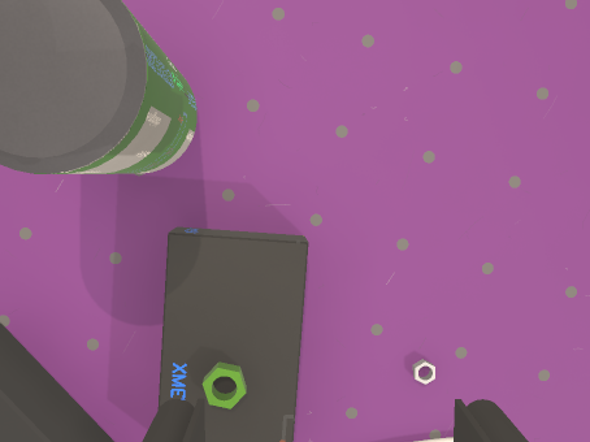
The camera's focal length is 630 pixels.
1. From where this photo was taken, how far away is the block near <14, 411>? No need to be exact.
25 cm
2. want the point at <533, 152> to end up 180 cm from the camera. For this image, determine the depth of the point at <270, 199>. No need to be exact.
29 cm
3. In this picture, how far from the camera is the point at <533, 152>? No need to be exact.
30 cm
